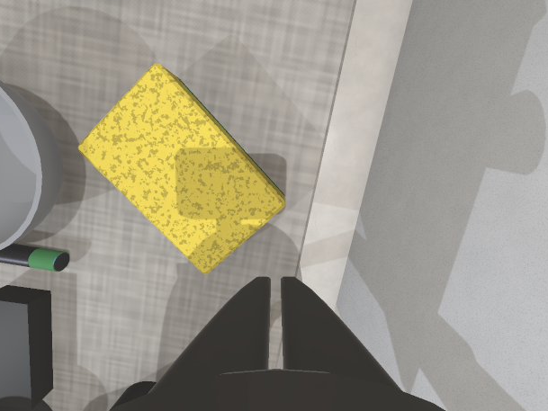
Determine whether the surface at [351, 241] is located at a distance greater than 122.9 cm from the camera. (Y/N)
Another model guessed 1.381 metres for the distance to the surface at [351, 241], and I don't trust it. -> N
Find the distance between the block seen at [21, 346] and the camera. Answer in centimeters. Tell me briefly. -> Close to 18.7 cm.
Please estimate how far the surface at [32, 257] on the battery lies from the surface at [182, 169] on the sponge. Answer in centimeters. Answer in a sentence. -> It comes to 13.1 cm.
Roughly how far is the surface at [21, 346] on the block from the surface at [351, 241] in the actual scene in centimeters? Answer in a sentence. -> I get 98.2 cm.
